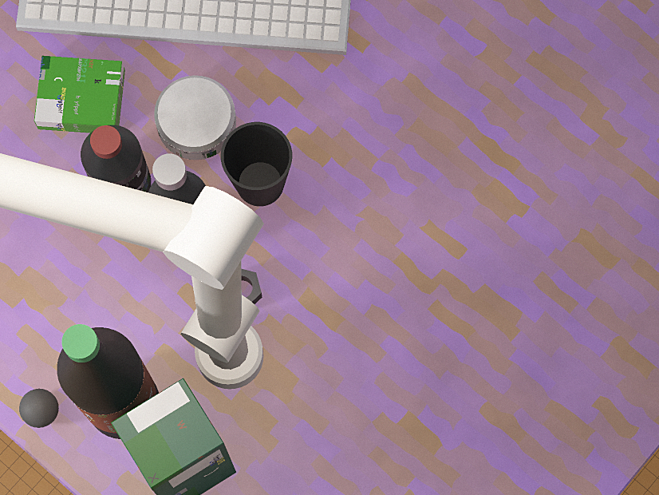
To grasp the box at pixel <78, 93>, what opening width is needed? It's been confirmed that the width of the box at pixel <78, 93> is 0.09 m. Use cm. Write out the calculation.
Physical size ≈ 9.0 cm, as given
There's nothing to calculate: the width is 9.0 cm.
